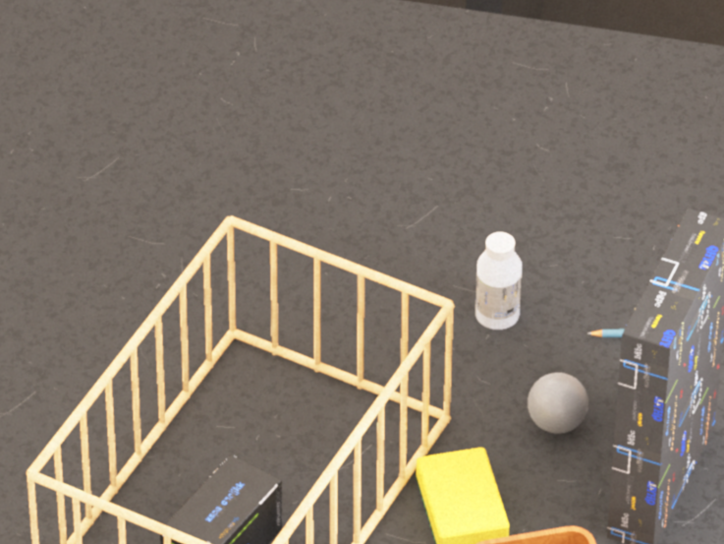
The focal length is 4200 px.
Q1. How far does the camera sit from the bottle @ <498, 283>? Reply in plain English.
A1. The bottle @ <498, 283> is at a depth of 4.5 meters.

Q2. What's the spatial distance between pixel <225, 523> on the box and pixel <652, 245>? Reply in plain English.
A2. Measured in 3D, the distance from pixel <225, 523> on the box to pixel <652, 245> is 0.7 meters.

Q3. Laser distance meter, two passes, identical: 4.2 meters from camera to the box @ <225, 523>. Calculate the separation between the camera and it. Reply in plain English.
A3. Along the camera's viewing axis, the box @ <225, 523> is 4.2 meters out.

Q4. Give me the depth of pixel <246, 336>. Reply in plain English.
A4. The range from the camera to pixel <246, 336> is 4.5 meters.

